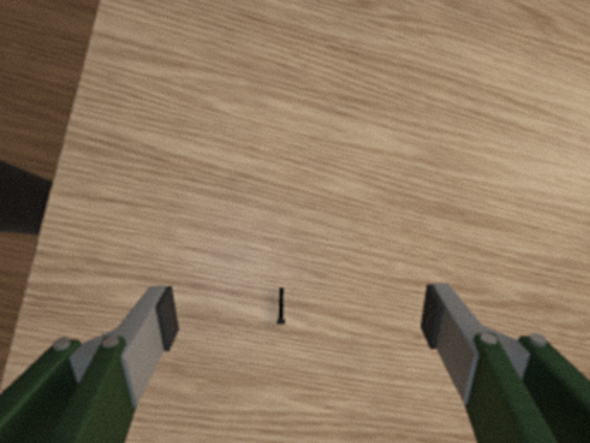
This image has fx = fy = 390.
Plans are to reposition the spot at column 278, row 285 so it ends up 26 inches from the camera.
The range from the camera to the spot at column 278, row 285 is 13 inches.
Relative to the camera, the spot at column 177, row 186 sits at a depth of 13 inches.
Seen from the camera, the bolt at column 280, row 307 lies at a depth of 13 inches.
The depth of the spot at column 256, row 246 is 13 inches.
